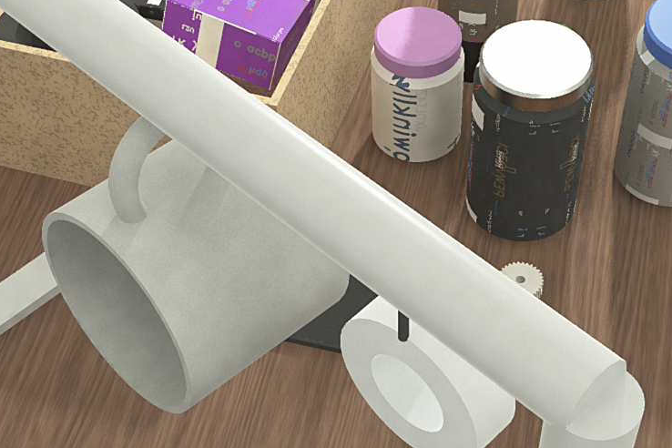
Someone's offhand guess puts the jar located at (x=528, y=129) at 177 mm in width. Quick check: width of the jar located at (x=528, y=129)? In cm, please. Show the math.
Depth ≈ 84.3 cm
Edges: (471, 127), (585, 134)
Size in pixels = √((585 − 471)² + (134 − 127)²) = 114 px
Focal length ≈ 1290 px
True size = depth × size in pixels ÷ focal length = 84.3 × 114 ÷ 1290 = 7.4 cm
